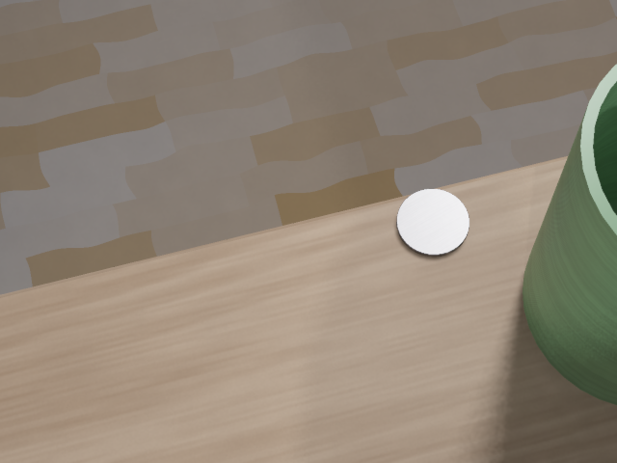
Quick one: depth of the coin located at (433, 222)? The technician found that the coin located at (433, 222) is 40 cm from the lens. 40 cm
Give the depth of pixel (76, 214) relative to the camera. 152.2 cm
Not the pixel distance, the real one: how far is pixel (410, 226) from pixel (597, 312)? 9.8 cm
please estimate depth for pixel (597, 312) 31.9 cm
